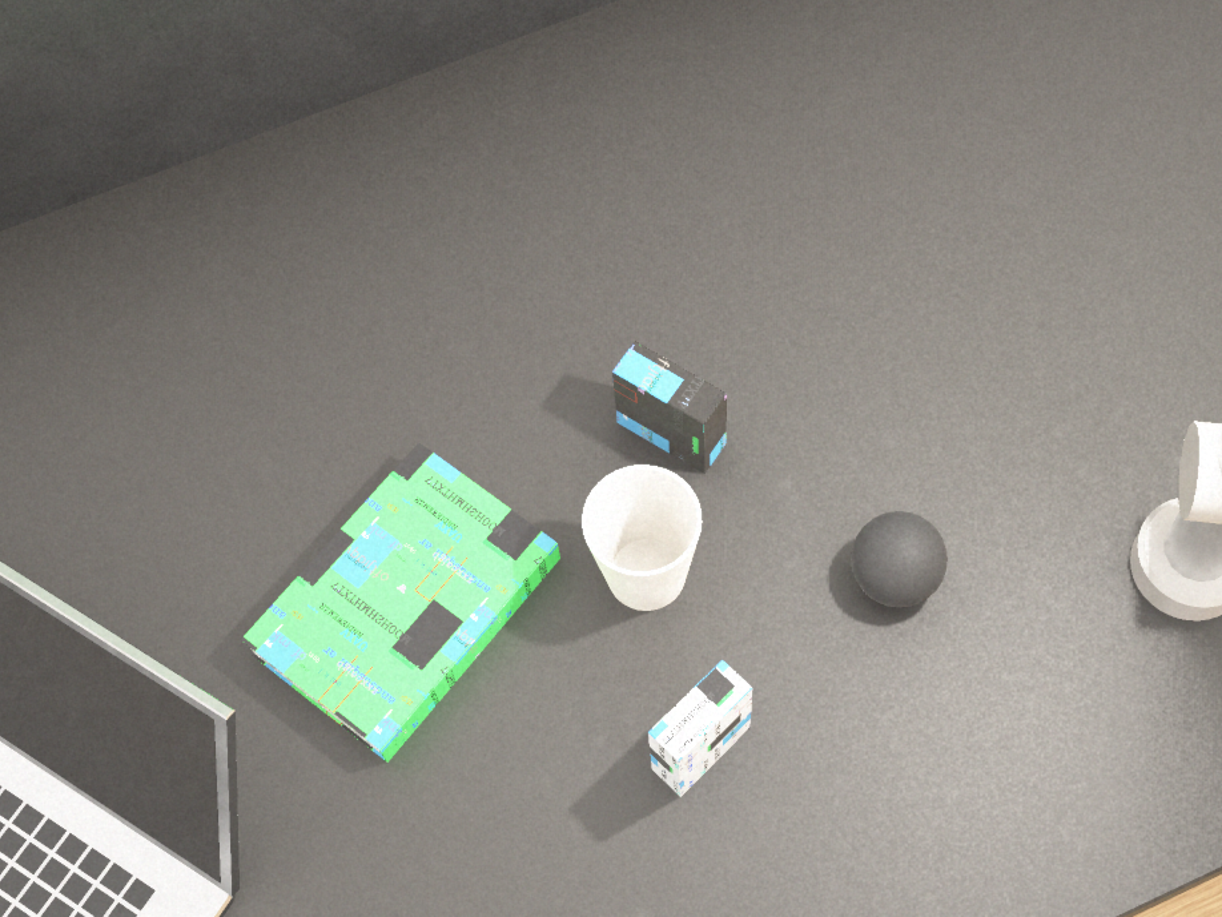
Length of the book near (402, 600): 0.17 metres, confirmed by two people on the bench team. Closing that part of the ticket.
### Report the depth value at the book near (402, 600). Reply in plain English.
It's 1.22 metres away.

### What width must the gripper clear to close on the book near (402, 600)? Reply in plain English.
0.12 metres

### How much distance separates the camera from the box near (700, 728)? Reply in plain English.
That's 1.12 metres.

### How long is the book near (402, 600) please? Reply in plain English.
0.17 metres.

